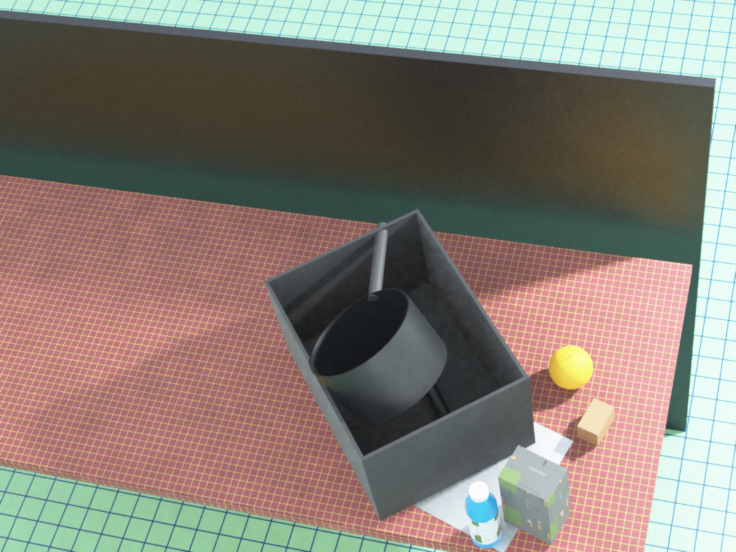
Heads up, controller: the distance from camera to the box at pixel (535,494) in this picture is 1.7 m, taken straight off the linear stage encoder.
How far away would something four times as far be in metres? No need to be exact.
6.8 m

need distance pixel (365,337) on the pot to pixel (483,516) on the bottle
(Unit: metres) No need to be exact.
0.3 m

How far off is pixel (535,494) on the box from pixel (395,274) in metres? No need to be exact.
0.4 m

